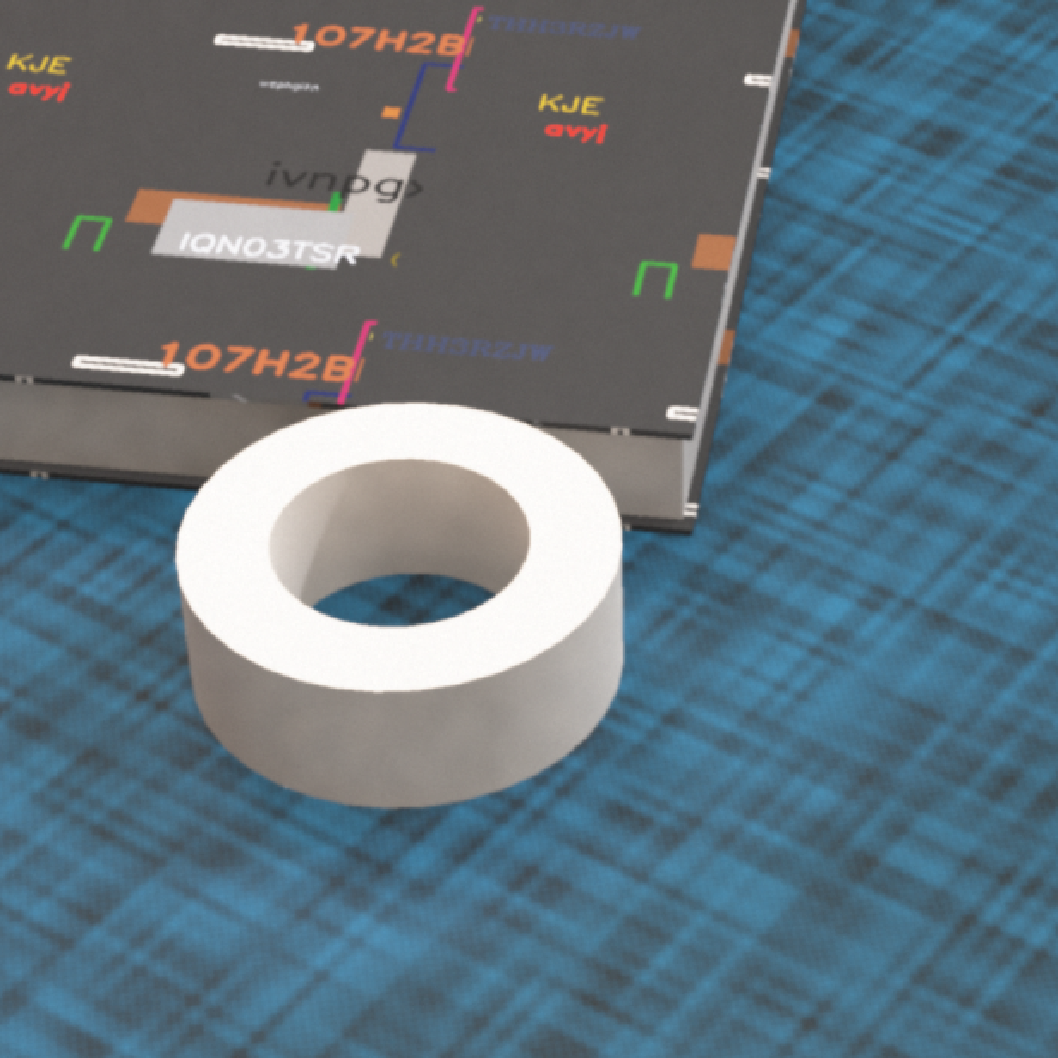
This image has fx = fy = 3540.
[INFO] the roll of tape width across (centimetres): 5.2
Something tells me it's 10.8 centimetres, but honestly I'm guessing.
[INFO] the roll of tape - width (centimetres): 5.2
